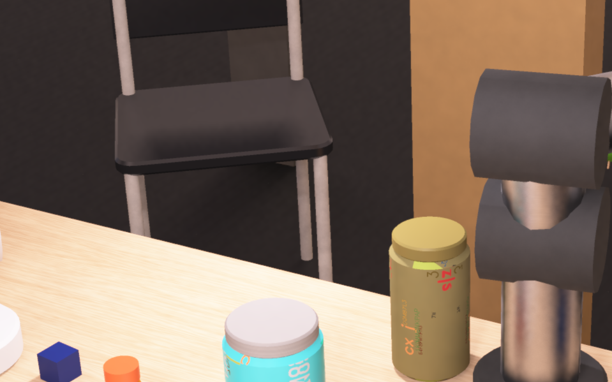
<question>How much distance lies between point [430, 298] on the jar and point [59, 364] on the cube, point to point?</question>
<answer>roughly 37.6 cm</answer>
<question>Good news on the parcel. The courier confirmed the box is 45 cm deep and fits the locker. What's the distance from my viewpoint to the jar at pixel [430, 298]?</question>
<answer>Close to 129 cm.</answer>
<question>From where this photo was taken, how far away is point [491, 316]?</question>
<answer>About 248.6 cm from the camera.</answer>
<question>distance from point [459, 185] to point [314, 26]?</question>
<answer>About 254 cm, straight-line.</answer>
